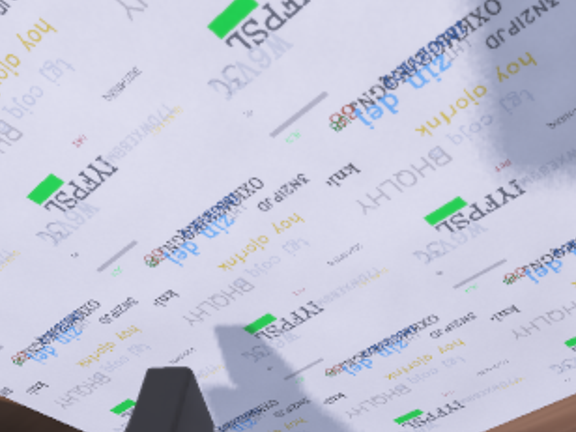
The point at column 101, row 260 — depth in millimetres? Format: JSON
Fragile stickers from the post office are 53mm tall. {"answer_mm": 135}
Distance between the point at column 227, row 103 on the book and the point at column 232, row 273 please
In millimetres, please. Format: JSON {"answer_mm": 41}
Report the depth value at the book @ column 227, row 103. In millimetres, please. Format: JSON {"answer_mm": 106}
